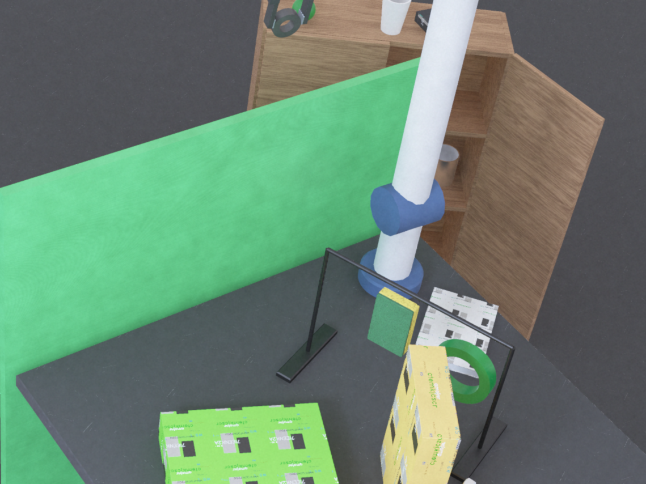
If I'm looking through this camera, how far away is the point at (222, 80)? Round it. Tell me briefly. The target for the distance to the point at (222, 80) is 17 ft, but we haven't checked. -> Looks like 15 ft.
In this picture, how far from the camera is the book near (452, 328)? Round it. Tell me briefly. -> I'd estimate 9 ft.
